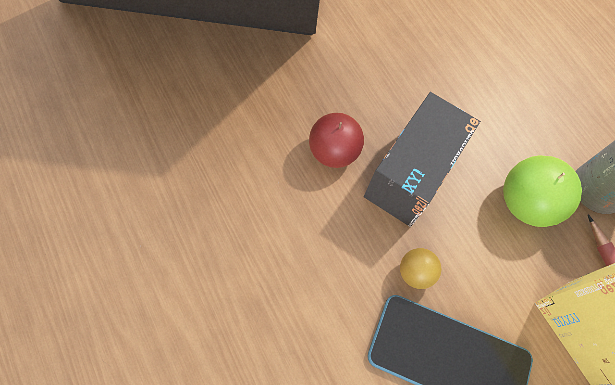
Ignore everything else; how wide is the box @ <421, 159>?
0.063 m
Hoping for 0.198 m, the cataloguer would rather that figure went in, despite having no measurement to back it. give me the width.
0.063 m
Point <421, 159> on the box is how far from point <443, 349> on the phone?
0.196 m
